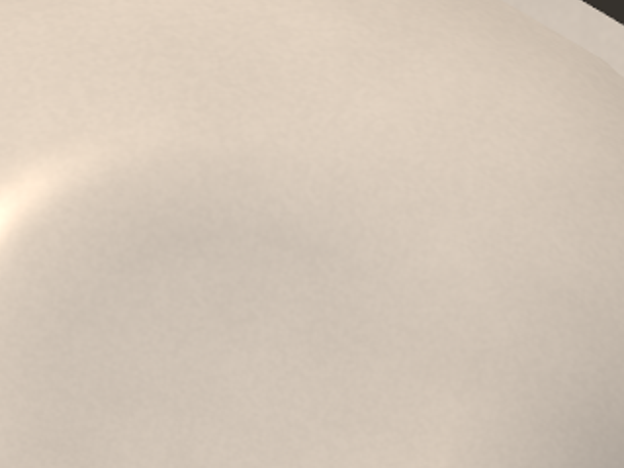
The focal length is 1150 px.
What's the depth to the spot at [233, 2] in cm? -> 10.7
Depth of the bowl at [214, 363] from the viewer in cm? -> 13.3
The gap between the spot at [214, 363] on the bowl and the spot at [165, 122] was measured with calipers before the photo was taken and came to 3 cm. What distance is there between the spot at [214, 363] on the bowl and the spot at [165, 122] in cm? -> 3
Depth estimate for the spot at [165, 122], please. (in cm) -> 12.5
